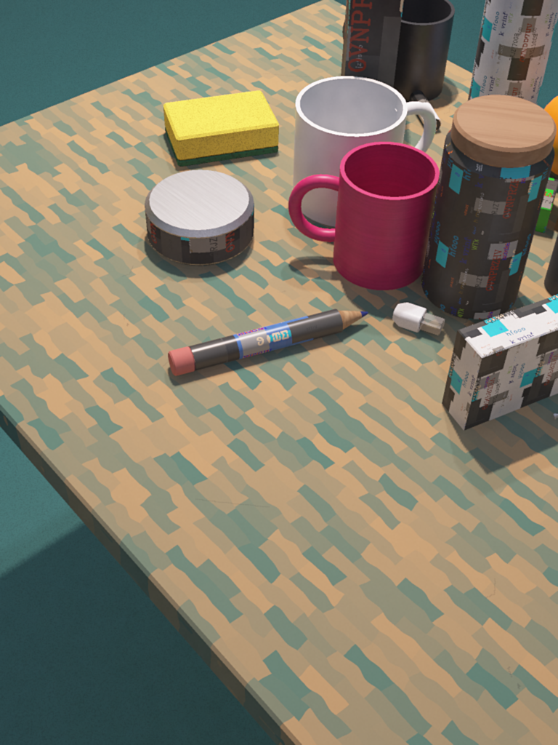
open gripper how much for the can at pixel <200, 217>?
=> Around 83 millimeters
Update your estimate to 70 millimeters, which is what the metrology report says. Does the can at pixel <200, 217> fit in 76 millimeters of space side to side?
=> Yes
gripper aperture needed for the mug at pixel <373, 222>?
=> Around 90 millimeters
